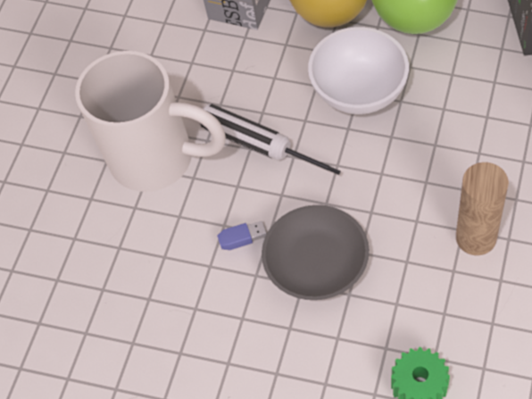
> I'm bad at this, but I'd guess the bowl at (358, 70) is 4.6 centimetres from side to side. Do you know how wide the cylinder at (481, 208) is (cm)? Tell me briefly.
The true width of the cylinder at (481, 208) is 3.1 cm.
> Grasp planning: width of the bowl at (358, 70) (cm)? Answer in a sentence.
The width across the bowl at (358, 70) works out to 8.2 cm.
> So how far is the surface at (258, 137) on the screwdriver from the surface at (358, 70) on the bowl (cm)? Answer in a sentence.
A string stretched from the surface at (258, 137) on the screwdriver to the surface at (358, 70) on the bowl would measure 11.3 cm.
